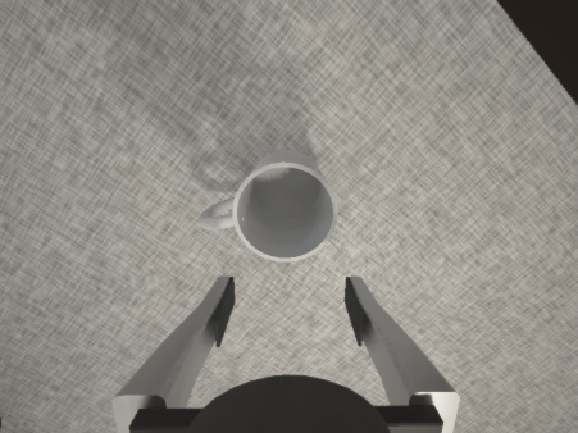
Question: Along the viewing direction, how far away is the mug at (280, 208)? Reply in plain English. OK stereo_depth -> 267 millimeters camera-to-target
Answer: The camera is separated from the mug at (280, 208) by 267 millimeters.

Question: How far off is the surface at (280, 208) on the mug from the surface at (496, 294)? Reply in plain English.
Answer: Taking depth into account, the surface at (280, 208) on the mug and the surface at (496, 294) are 269 millimeters apart.

